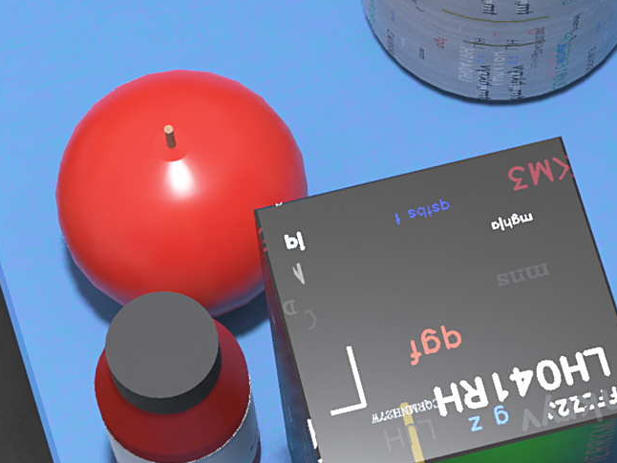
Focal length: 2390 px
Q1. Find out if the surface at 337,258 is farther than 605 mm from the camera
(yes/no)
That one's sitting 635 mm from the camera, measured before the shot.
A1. yes

